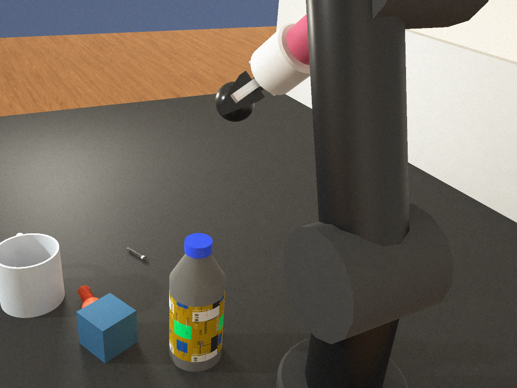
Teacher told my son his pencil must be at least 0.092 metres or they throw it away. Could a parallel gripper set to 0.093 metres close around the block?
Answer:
yep
